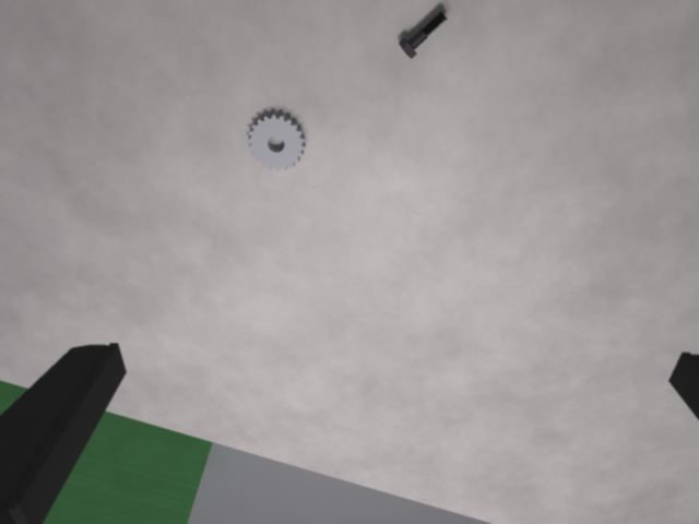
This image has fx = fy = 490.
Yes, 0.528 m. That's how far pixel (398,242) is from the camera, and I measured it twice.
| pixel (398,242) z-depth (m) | 0.528 |
